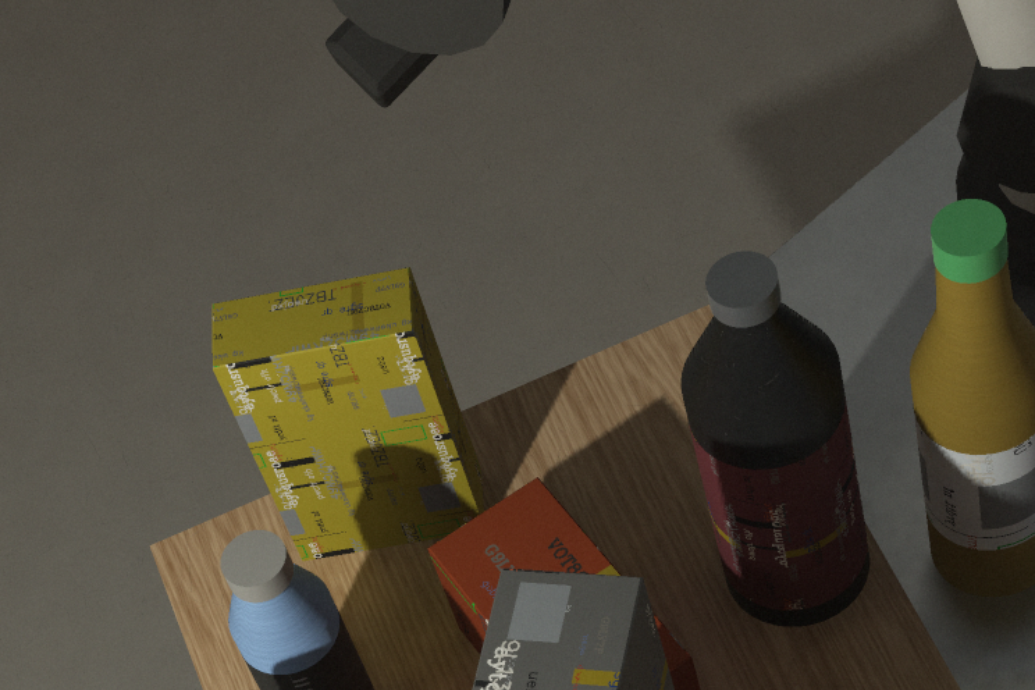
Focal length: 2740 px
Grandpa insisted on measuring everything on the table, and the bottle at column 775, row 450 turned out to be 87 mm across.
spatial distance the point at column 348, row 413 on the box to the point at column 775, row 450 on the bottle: 276 mm
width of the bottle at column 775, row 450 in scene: 87 mm
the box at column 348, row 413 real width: 128 mm
